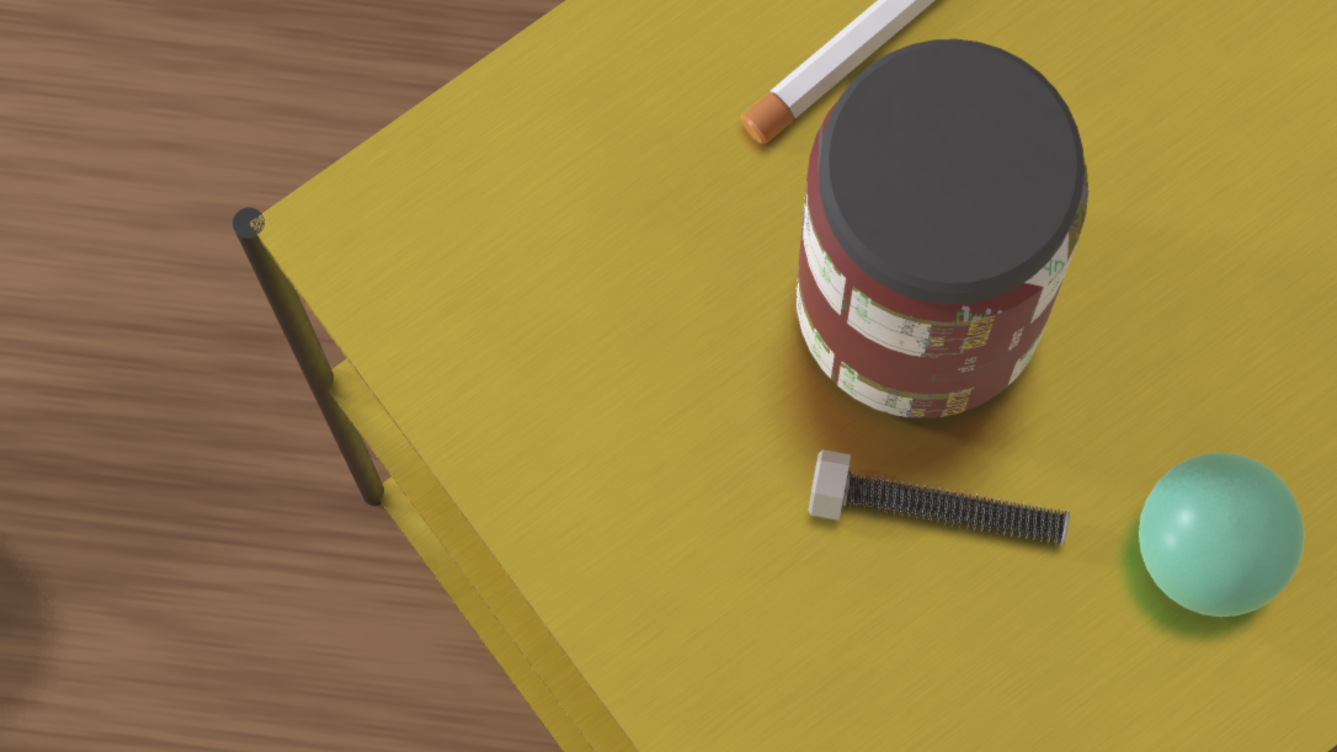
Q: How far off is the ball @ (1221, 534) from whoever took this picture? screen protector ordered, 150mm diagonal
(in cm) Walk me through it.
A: Real span ≈ 4.2 cm
Endpoints: (1163, 476), (1280, 592)
Apparent span = √((1280 - 1163)² + (592 - 476)²) = 165 px
Focal length ≈ 3710 px
Depth = focal length · real span / apparent span = 3710 · 4.2 / 165 = 94.4 cm
